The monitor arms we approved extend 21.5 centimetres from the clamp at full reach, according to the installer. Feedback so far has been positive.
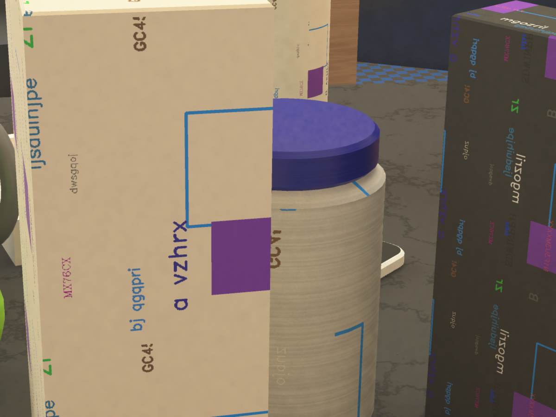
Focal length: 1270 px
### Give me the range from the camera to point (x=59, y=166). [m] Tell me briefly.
Around 0.317 m.

